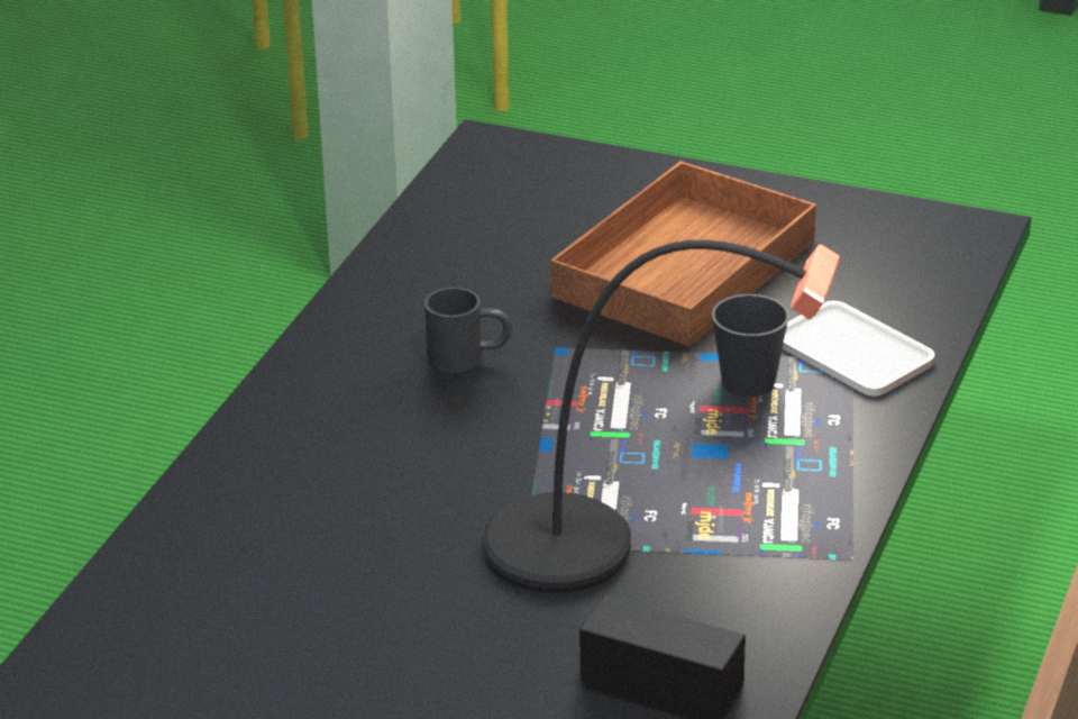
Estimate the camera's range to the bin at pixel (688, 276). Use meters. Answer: 3.42 m
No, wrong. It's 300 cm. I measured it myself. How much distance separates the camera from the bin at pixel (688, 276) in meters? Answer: 3 m
